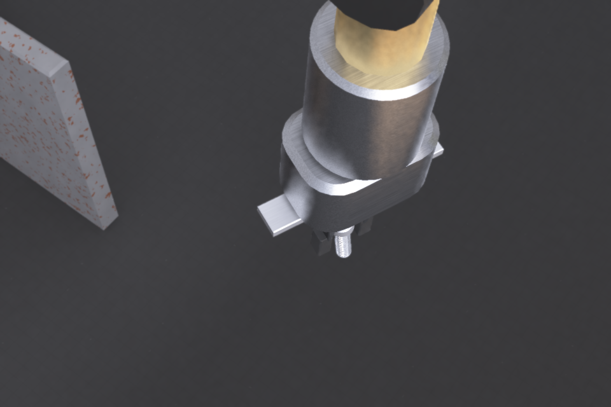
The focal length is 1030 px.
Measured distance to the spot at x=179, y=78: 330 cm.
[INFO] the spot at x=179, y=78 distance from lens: 330 cm
